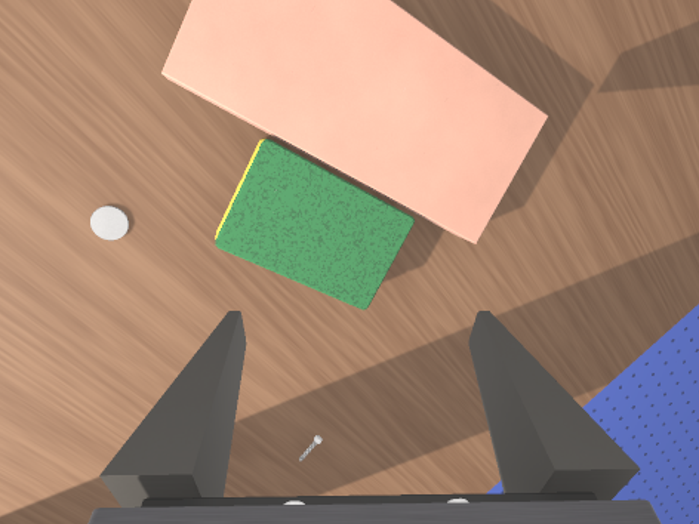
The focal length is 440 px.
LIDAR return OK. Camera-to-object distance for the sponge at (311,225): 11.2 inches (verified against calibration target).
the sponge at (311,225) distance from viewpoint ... 11.2 inches
